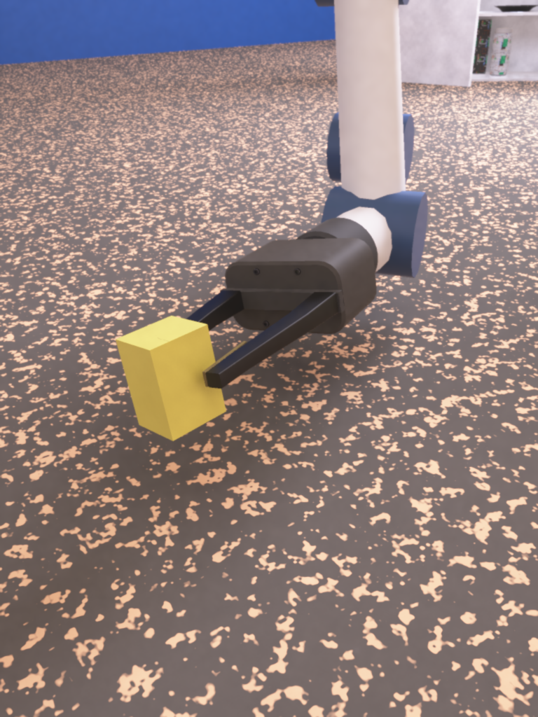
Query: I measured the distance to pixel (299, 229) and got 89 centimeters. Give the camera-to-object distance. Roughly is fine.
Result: 89 centimeters
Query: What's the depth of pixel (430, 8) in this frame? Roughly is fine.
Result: 212 centimeters
